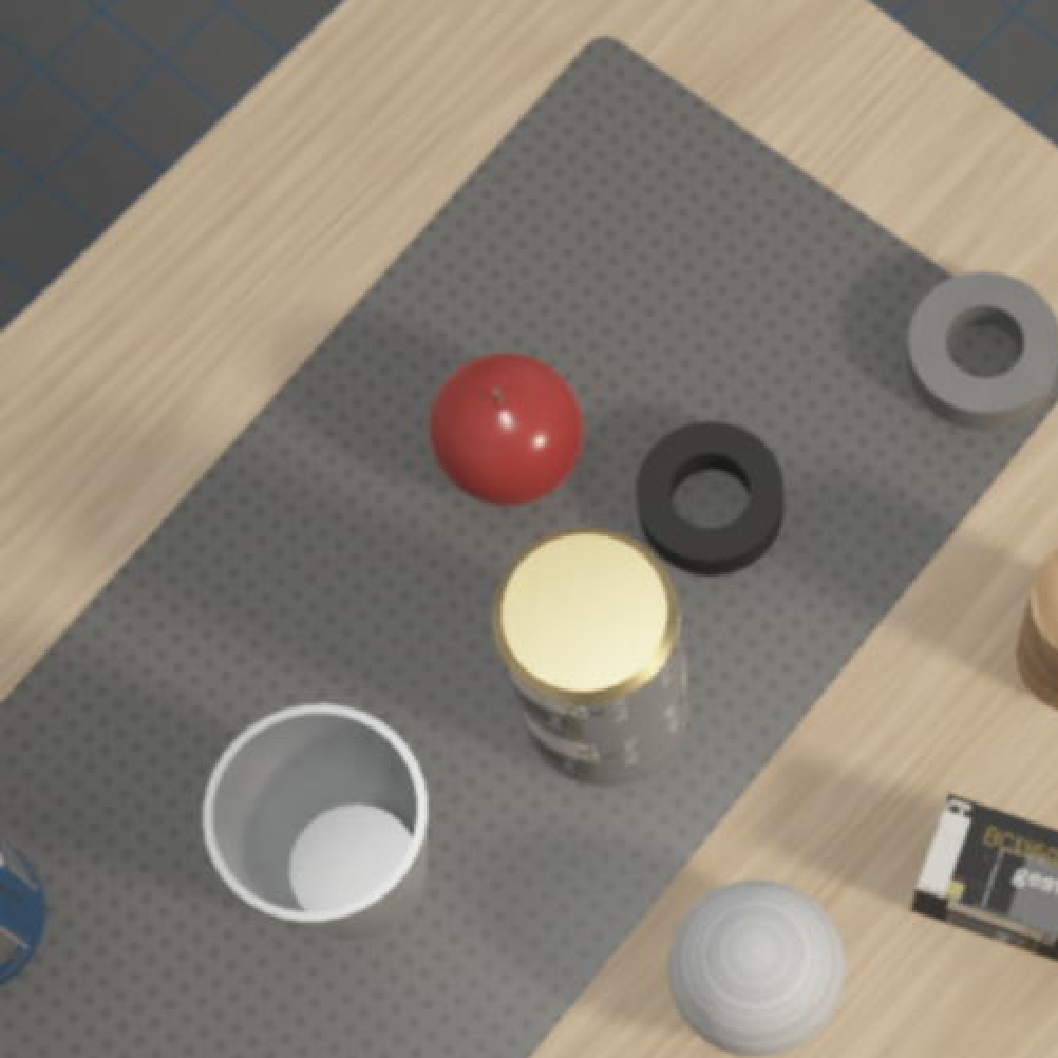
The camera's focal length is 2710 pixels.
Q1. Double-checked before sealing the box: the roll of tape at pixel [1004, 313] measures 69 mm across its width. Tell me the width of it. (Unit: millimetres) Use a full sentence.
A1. For the roll of tape at pixel [1004, 313], the width is 69 mm.

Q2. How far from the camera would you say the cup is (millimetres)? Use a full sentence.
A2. The distance from the camera to the cup is 1185 mm.

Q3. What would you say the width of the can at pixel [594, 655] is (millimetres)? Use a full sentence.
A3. The physical width of the can at pixel [594, 655] comes out to 69 mm.

